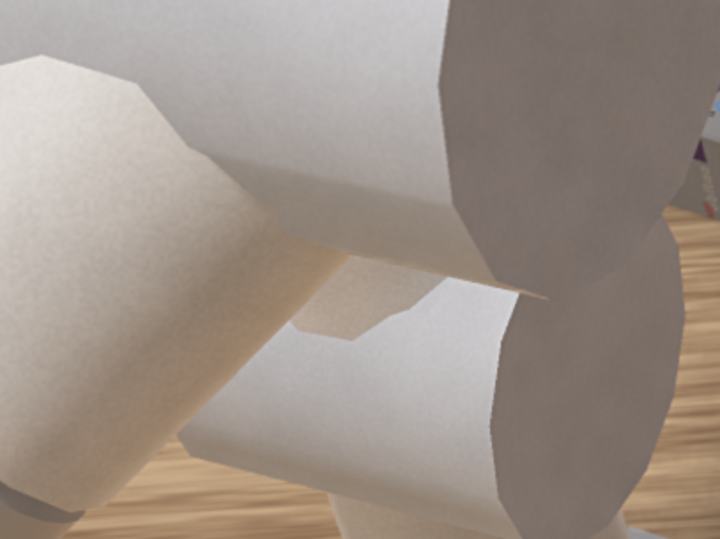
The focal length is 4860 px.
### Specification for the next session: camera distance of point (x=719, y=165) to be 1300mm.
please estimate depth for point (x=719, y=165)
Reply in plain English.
The camera is 1095mm from point (x=719, y=165).

